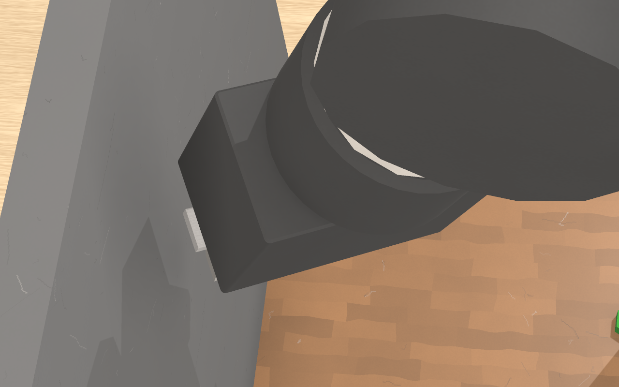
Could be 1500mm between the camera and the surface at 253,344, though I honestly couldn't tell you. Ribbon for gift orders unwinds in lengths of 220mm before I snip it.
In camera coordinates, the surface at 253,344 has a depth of 706mm.
